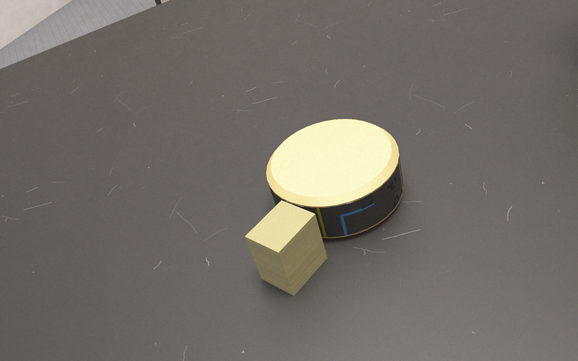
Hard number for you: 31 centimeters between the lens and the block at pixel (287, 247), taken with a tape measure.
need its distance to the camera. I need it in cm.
31 cm
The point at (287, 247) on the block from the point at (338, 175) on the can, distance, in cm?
6.2 cm
